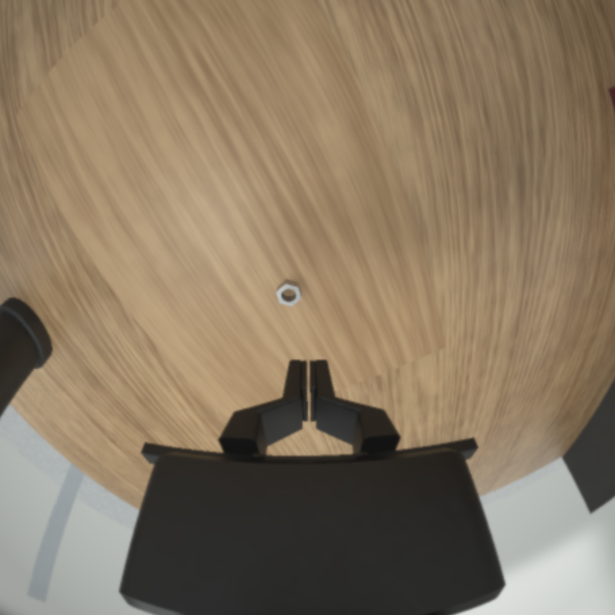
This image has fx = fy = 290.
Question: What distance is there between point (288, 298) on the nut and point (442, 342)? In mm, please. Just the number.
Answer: 148

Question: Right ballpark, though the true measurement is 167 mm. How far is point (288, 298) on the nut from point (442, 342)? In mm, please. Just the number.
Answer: 167

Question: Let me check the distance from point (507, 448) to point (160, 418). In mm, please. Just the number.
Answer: 640

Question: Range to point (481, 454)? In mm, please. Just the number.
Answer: 445

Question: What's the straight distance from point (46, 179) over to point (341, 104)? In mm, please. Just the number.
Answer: 262

